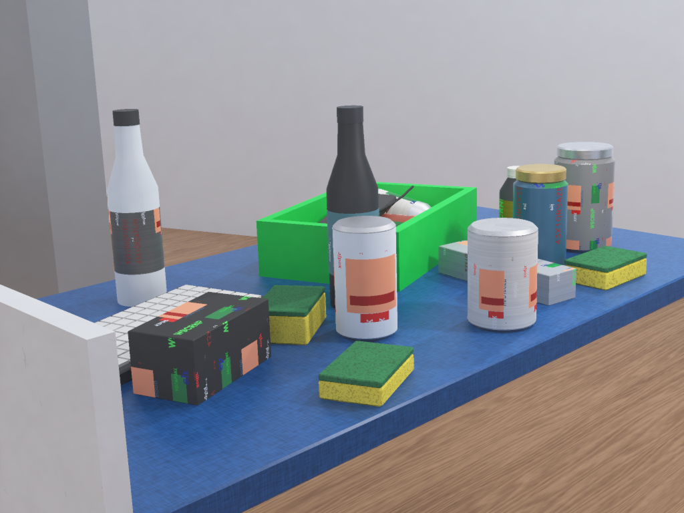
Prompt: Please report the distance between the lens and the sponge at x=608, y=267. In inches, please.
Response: 44.1

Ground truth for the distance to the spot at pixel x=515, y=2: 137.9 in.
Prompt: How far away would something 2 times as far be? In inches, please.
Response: 275.8

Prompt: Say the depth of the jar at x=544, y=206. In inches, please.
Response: 45

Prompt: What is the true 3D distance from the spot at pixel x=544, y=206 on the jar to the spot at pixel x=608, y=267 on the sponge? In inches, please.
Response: 4.1

